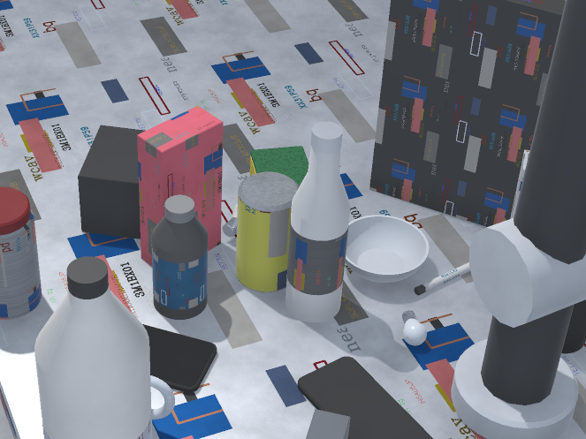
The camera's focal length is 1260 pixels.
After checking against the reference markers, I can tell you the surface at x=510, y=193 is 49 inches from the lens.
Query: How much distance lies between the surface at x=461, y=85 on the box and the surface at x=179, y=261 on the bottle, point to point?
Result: 13 inches
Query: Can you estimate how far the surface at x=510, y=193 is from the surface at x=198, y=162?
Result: 12 inches
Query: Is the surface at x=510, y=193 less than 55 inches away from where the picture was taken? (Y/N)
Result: Y
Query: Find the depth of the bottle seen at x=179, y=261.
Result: 44 inches
